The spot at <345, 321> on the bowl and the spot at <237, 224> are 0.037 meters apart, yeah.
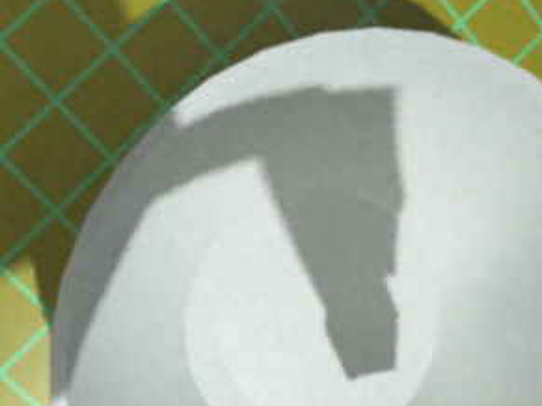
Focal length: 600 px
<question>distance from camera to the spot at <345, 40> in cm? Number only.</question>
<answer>11.1</answer>
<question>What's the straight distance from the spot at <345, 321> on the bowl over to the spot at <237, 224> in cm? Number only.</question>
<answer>3.7</answer>
